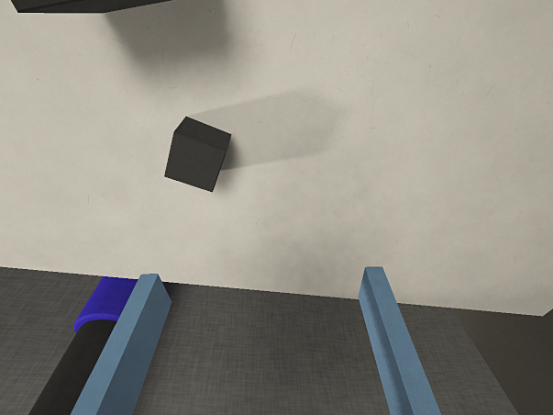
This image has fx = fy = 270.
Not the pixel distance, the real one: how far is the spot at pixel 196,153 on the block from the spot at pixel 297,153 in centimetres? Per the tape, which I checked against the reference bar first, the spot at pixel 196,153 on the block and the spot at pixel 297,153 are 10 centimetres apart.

10 centimetres

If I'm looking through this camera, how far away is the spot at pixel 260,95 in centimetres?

24 centimetres

